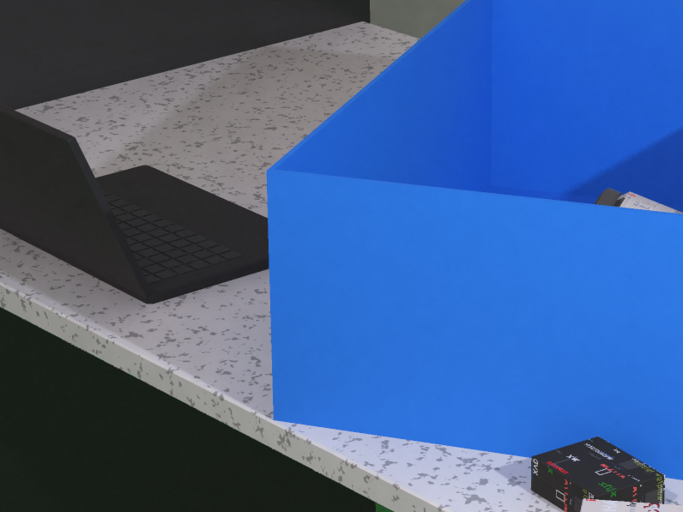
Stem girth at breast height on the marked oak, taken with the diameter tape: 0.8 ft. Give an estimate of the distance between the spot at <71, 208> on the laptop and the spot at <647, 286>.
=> 2 ft
